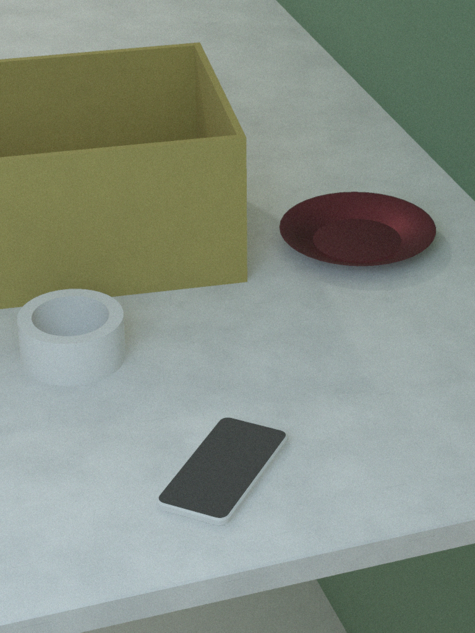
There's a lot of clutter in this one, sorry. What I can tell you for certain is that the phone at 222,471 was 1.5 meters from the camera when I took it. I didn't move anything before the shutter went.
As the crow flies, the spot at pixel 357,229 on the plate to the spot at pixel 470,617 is 0.6 meters.
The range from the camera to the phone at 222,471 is 1.5 meters.
